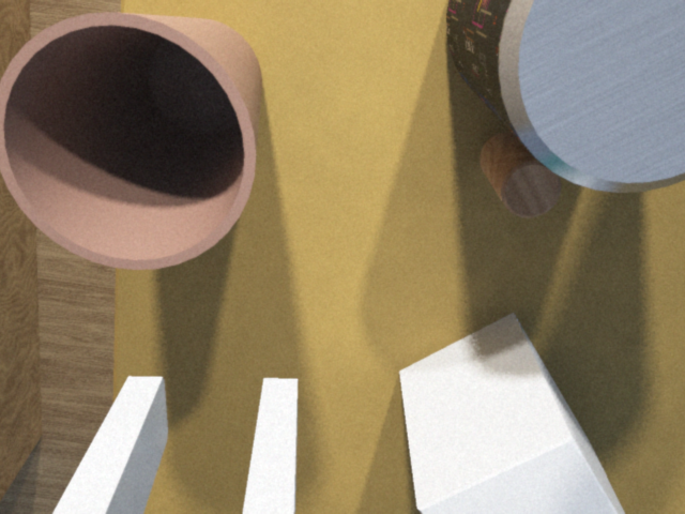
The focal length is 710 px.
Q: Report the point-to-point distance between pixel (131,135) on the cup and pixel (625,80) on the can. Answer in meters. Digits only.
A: 0.166
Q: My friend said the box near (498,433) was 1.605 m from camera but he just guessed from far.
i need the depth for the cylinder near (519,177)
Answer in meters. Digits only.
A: 0.252
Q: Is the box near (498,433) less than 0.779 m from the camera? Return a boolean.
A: True
